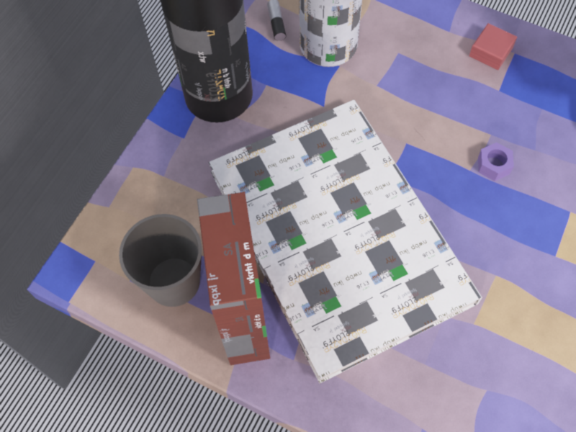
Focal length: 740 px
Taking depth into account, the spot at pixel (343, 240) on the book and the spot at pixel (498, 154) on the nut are 19.4 cm apart.
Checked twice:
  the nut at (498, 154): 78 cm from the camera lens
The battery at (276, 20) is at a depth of 85.6 cm.
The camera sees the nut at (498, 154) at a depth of 78 cm.
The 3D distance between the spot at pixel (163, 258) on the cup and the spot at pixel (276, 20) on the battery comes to 31.4 cm.
